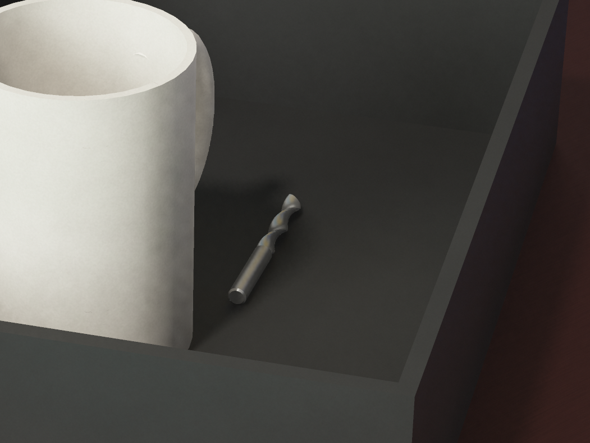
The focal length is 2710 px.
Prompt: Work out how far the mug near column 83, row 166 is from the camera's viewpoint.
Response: 83.5 cm

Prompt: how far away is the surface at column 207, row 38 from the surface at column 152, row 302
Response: 20.3 cm

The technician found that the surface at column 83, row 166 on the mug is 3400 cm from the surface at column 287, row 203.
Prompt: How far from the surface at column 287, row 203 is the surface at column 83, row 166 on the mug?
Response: That 3400 cm doesn't fit this picture. I'd estimate 15.8 cm.

